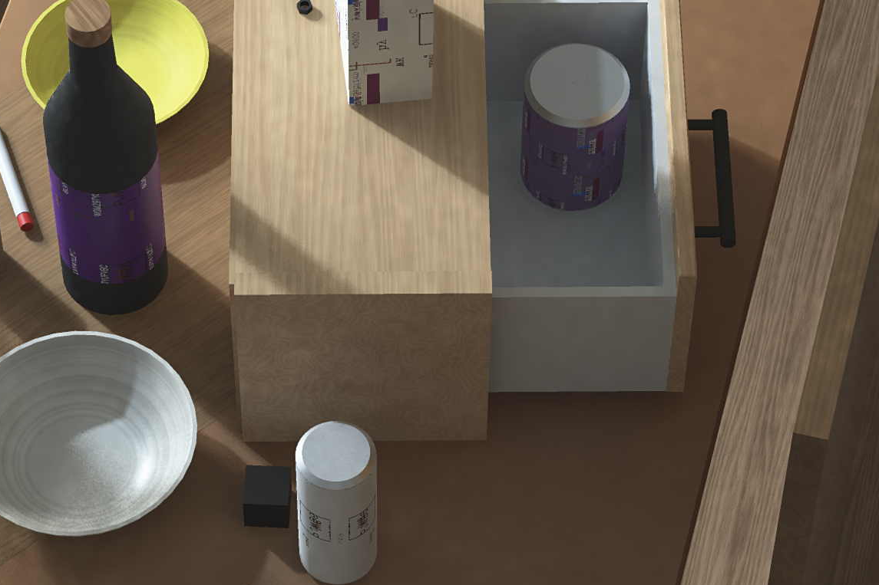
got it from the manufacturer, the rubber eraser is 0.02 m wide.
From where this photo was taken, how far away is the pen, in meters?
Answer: 2.8
